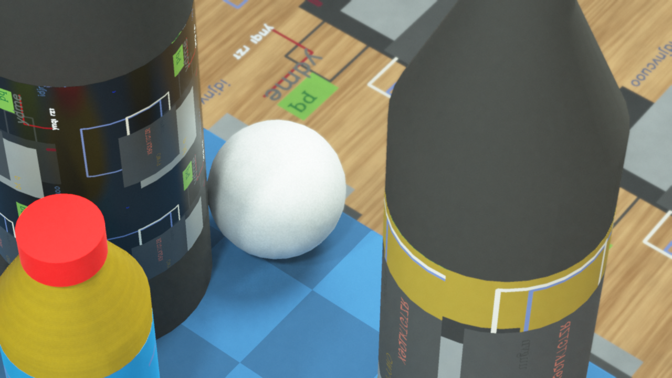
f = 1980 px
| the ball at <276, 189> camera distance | 78 cm |
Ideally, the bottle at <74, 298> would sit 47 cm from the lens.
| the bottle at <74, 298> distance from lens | 67 cm |
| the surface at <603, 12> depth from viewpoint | 216 cm |
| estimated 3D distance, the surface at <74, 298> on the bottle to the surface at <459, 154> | 15 cm |
